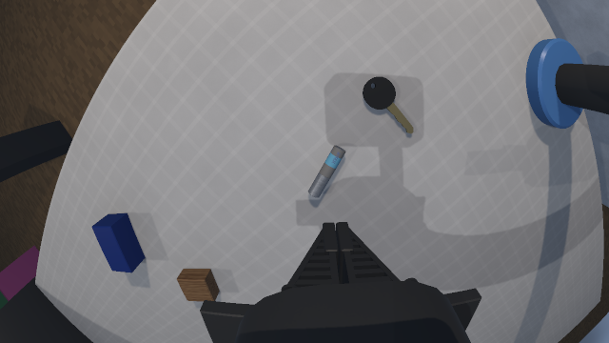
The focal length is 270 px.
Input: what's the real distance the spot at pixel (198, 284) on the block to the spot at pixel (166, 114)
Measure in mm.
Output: roughly 166 millimeters
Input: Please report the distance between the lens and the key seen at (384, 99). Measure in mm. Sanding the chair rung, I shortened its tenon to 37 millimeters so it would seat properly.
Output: roughly 195 millimeters
